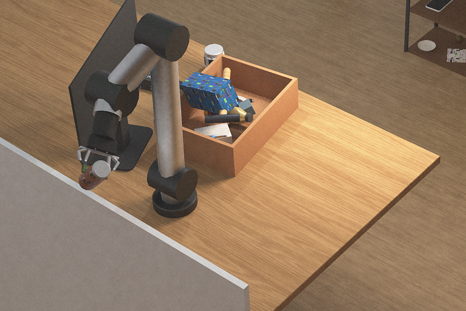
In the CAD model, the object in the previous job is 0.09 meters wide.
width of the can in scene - 0.05 meters
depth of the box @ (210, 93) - 3.83 meters
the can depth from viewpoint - 3.26 meters
